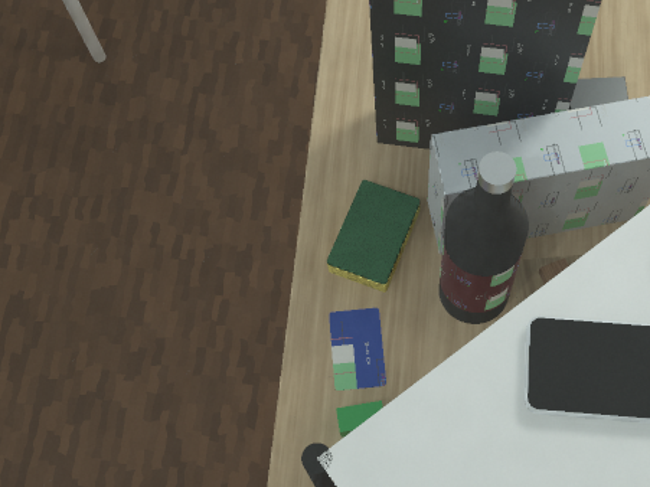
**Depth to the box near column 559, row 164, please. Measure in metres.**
about 0.953 metres

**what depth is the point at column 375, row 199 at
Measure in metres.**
about 1.094 metres

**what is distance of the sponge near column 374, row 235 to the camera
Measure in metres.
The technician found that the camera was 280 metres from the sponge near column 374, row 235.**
It looks closer to 1.078 metres, so I'd double-check that 280 metres.

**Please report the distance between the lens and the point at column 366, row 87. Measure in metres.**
about 1.182 metres

